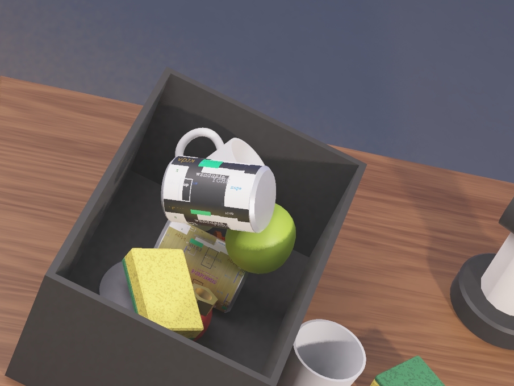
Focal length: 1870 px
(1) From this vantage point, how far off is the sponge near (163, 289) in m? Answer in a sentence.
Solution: Relative to the camera, the sponge near (163, 289) sits at a depth of 2.01 m.
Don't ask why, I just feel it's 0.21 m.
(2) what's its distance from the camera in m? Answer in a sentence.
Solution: The range from the camera to the sponge near (163, 289) is 2.01 m.
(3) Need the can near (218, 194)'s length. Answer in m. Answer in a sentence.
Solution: The overall length of the can near (218, 194) works out to 0.13 m.
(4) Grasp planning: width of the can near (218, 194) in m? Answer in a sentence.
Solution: The span of the can near (218, 194) from edge to edge is 0.07 m.
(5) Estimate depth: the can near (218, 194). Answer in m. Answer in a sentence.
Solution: The distance from the camera to the can near (218, 194) is 2.02 m.
